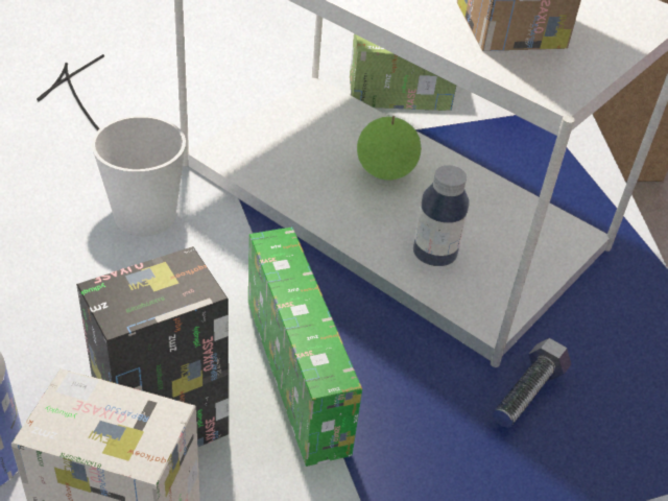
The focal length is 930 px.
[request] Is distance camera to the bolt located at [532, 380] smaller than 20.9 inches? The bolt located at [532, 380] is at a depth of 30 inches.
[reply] no
